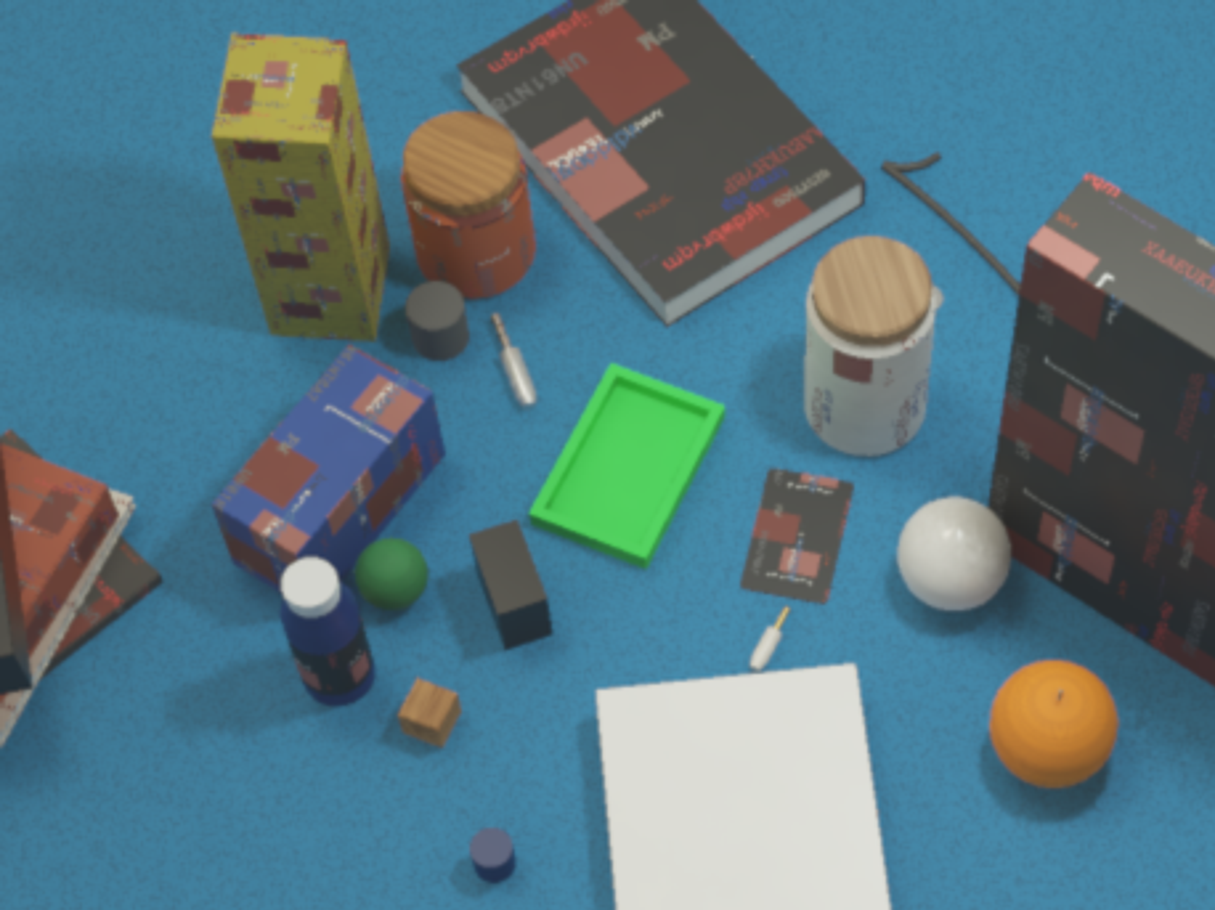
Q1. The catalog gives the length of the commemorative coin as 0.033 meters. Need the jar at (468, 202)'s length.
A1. 0.12 meters.

